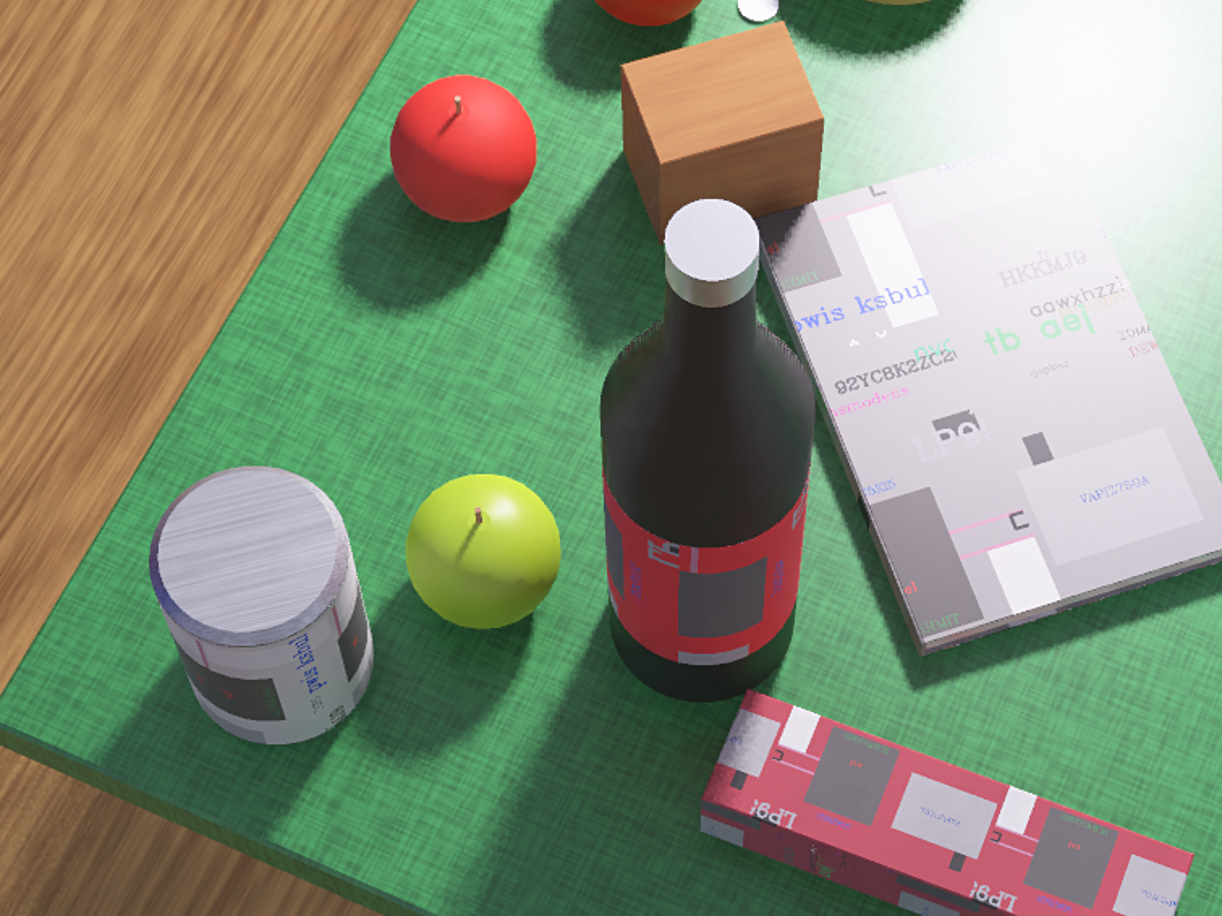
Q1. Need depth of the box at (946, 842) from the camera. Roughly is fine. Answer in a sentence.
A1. It's 44 inches away.

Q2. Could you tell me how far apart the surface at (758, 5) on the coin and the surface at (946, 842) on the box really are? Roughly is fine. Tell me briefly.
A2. Roughly 16 inches in a straight line.

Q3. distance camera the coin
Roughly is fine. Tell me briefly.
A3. About 52 inches from the camera.

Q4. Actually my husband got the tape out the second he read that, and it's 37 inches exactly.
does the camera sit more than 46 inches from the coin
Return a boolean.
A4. False

